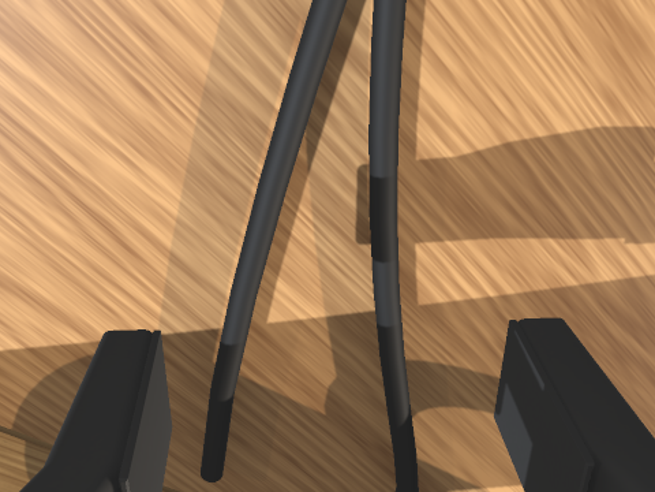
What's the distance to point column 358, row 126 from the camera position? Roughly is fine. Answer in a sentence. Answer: The depth of point column 358, row 126 is 16 cm.
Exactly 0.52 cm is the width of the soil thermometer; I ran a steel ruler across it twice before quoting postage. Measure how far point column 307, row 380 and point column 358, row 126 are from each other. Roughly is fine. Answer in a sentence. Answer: Measured point to point, point column 307, row 380 and point column 358, row 126 are 8 cm apart.
